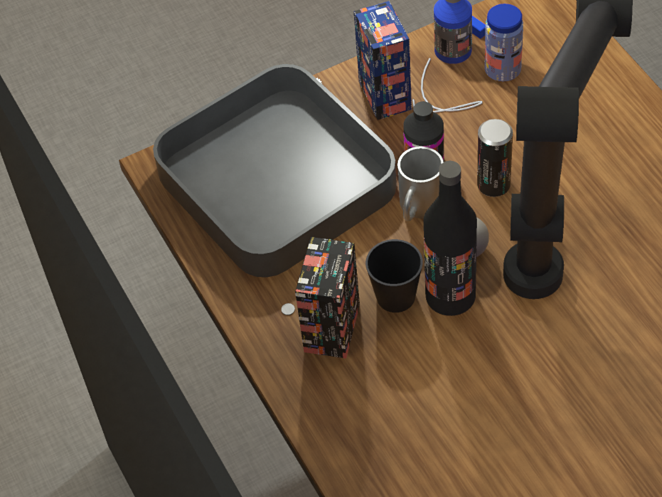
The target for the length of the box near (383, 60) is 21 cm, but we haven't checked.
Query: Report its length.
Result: Approximately 19 cm.
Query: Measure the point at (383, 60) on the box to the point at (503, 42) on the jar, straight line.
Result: Approximately 21 cm.
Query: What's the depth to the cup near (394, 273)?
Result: Approximately 236 cm.
